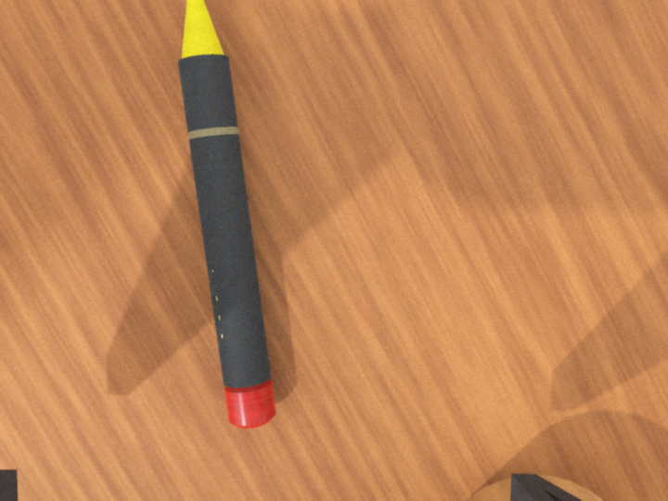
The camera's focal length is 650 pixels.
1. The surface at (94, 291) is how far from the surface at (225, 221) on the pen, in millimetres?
34 mm.
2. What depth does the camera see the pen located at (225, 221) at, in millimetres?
119 mm.
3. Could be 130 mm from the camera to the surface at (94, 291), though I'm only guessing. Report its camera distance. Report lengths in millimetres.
131 mm.
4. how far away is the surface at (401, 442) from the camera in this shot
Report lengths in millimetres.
134 mm.
